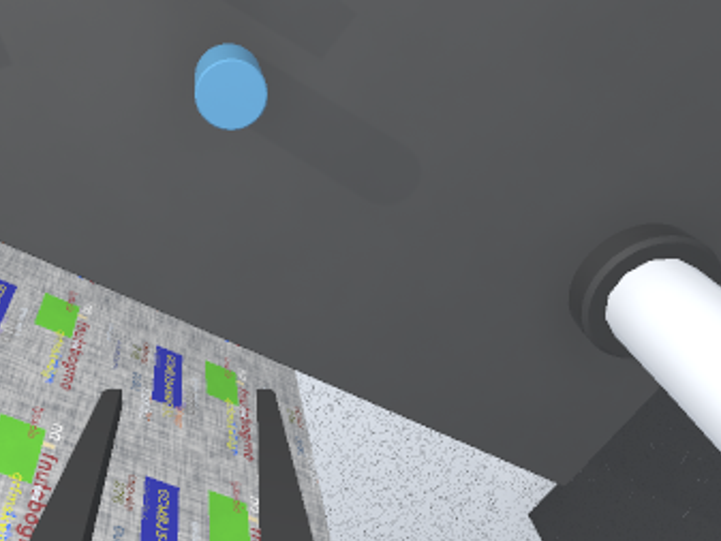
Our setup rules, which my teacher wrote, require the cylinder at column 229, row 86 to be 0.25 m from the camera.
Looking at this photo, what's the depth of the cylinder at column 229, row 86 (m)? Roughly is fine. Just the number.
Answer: 0.34
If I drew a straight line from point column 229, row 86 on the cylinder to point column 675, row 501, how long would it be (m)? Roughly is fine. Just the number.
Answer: 1.57
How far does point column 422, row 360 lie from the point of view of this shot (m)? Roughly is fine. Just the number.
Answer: 0.49
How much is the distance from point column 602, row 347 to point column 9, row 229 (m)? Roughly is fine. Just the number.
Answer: 0.38
